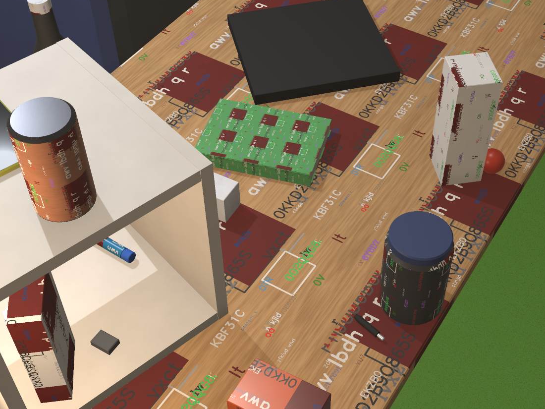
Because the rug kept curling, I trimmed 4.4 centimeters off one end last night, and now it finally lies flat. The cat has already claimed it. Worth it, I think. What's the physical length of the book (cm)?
19.6 centimeters.
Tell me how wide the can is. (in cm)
6.4 centimeters.
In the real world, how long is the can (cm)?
13.2 centimeters.
